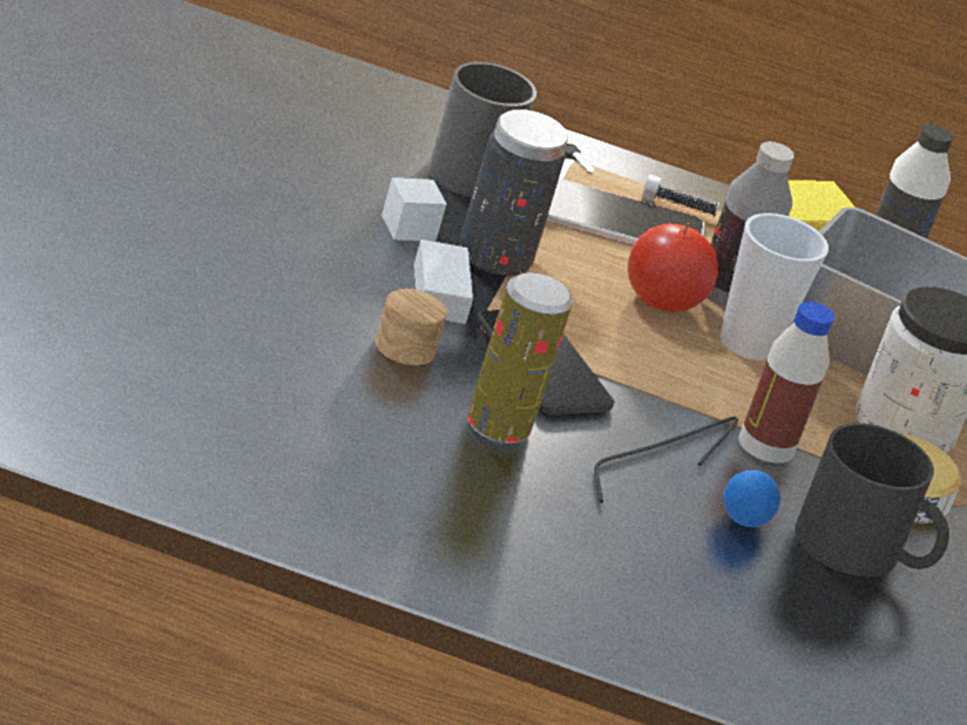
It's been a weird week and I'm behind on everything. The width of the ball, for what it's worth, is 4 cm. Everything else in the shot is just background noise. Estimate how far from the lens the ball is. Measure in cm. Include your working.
True size ≈ 4.0 cm (from the question)
Edges: (724, 498), (779, 498)
Apparent size = 779 - 724 = 55 px
Focal length ≈ 2940 px
Depth = focal length × true size / apparent size = 2940 × 4.0 / 55 = 213.8 cm
